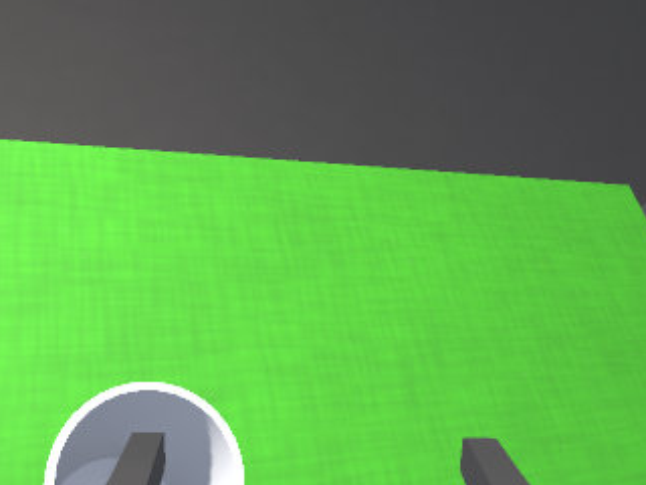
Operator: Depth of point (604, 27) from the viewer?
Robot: 247.6 cm.
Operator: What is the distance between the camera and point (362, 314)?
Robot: 40 cm.
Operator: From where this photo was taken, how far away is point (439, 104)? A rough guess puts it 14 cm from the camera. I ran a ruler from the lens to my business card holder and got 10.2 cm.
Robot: 185 cm.
